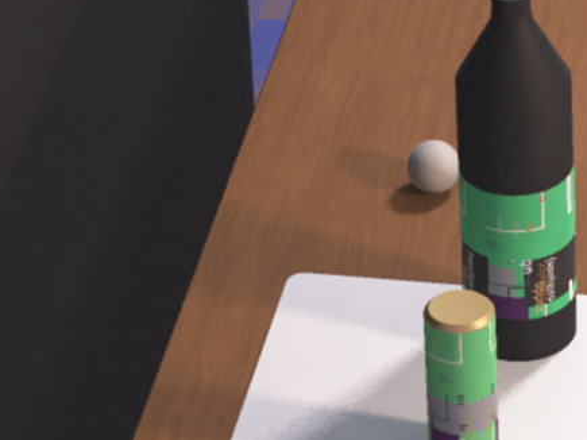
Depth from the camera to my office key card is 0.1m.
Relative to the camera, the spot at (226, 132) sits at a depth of 5.65m.
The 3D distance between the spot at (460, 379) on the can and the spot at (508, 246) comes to 0.15m.
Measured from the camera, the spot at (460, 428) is 4.21m away.
